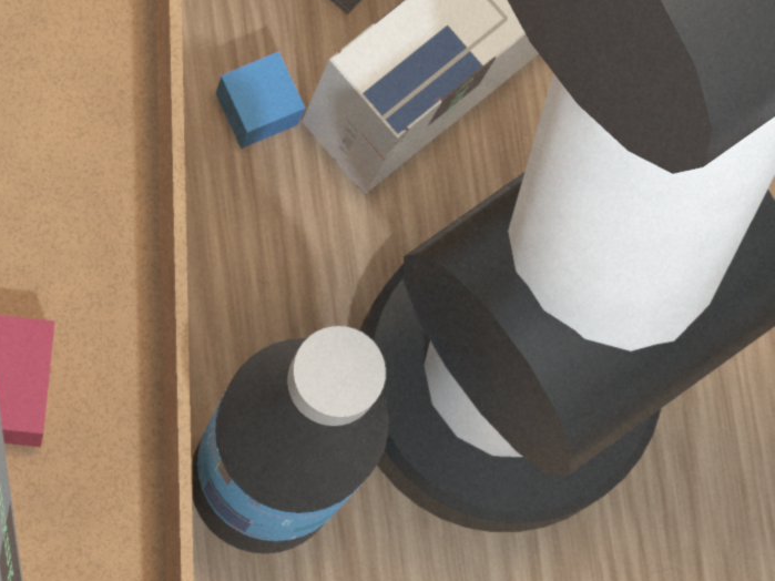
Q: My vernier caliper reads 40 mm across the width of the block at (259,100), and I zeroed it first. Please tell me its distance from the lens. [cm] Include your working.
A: Real size ≈ 4.0 cm (as stated)
Opposite edges: (225, 114), (294, 85)
Size in the image = √((294 − 225)² + (114 − 85)²) = 75 px
Focal length ≈ 2950 px
Depth = focal length × real size ÷ size in the image = 2950 × 4.0 ÷ 75 = 157.3 cm
